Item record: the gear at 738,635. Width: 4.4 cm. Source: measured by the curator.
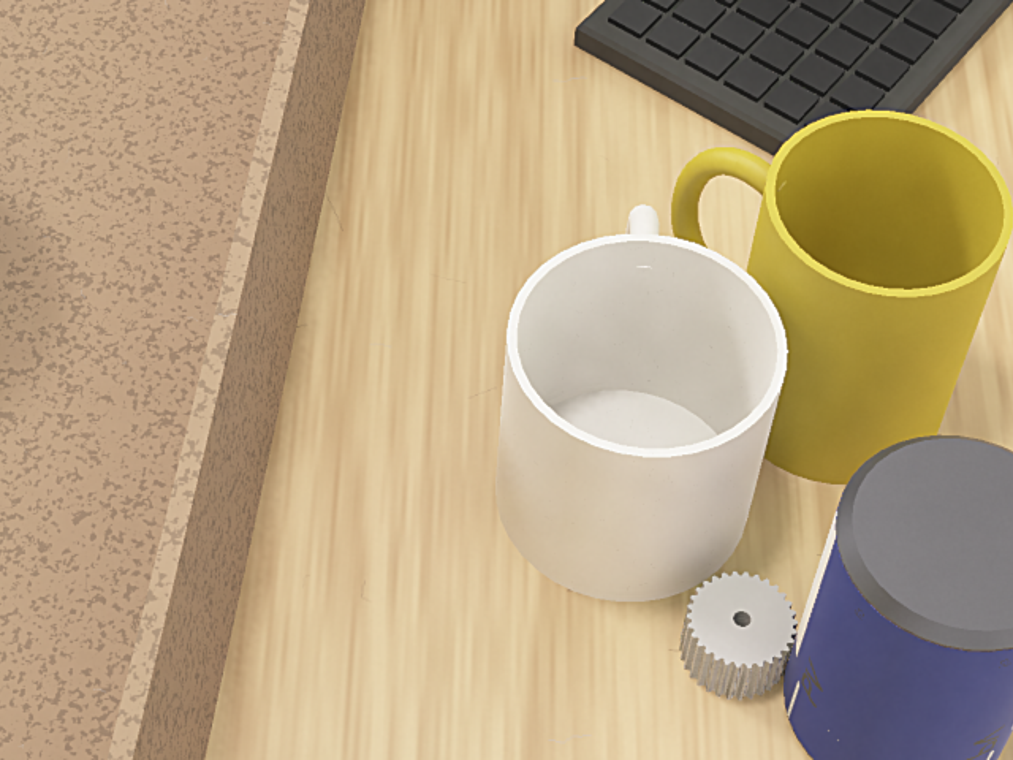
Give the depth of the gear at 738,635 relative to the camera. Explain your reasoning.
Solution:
Real size ~ 4.4 cm (from the question)
Opposite edges: (683, 620), (790, 651)
Apparent size = sqrt((790 - 683)**2 + (651 - 620)**2) = 111 px
Focal length ~ 2130 px
Distance = focal length * real size / apparent size = 2130 * 4.4 / 111 = 84.4 cm
